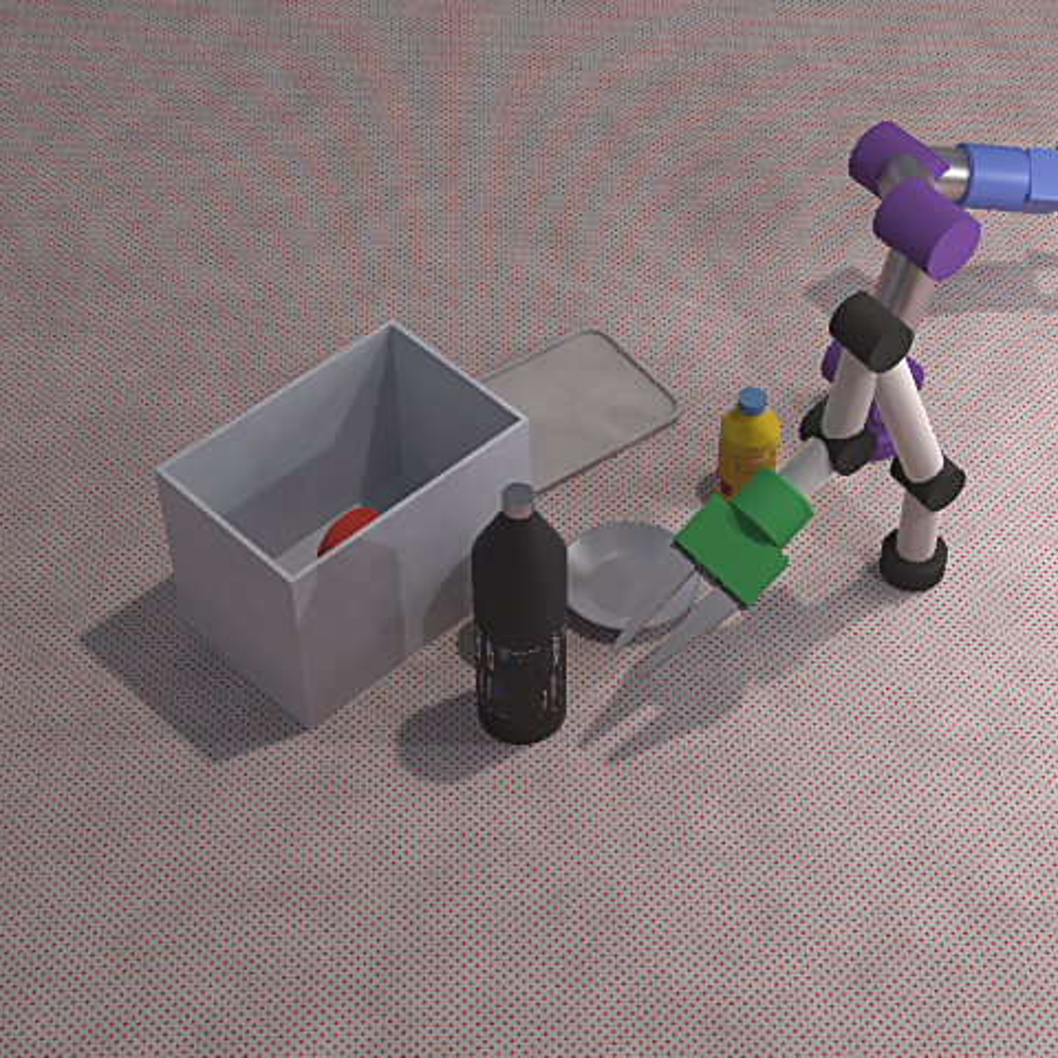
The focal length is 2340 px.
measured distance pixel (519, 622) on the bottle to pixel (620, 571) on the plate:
30 centimetres
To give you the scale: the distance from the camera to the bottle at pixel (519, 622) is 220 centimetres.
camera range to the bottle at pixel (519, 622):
220 centimetres
